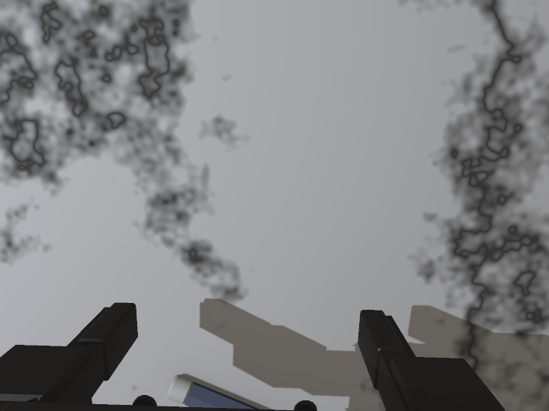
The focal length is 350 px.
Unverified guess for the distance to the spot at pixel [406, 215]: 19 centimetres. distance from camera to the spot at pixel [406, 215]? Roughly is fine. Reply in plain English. The range from the camera to the spot at pixel [406, 215] is 15 centimetres.
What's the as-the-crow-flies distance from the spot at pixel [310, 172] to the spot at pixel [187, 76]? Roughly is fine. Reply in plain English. In the real scene, the spot at pixel [310, 172] and the spot at pixel [187, 76] are separated by 6 centimetres, point to point.
